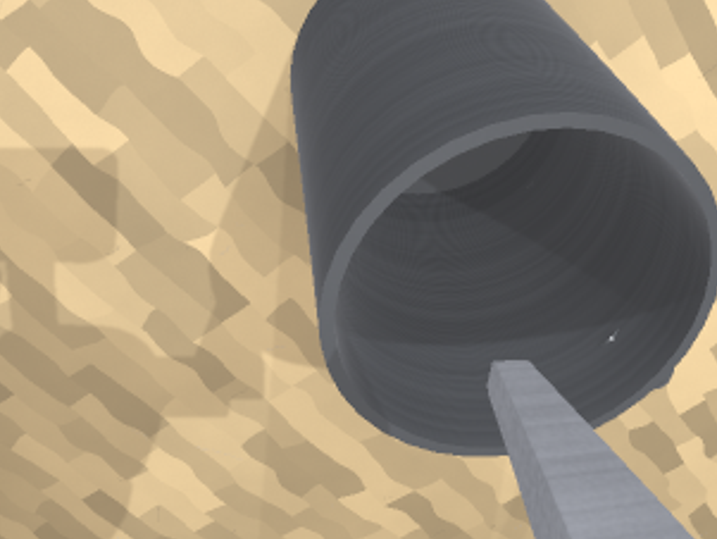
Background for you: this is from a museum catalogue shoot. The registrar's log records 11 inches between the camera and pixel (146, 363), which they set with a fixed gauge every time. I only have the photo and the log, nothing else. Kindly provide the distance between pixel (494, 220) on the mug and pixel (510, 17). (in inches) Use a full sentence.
Between pixel (494, 220) on the mug and pixel (510, 17), the distance is 2.9 inches.
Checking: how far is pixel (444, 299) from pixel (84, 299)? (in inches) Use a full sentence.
Going straight from pixel (444, 299) to pixel (84, 299) covers 4.6 inches.
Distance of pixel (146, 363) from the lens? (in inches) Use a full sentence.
In camera coordinates, pixel (146, 363) has a depth of 11 inches.
